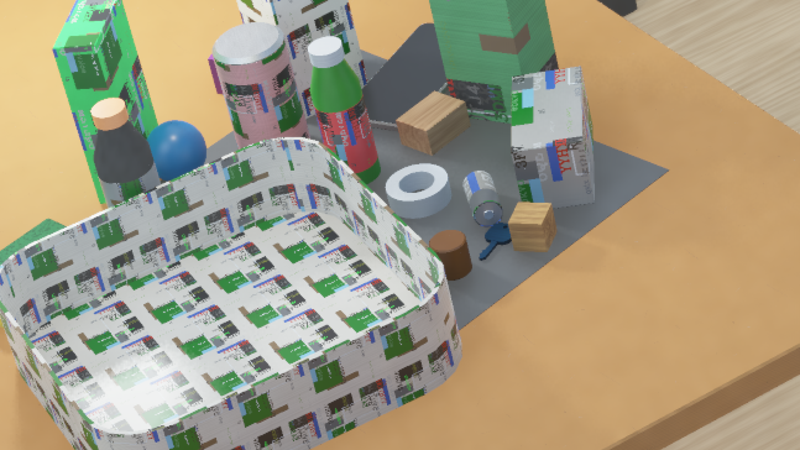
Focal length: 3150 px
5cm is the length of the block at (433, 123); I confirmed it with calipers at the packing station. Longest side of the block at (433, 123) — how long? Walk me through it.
True size = 5.0 cm (from the question)
Answer: 5.0 cm
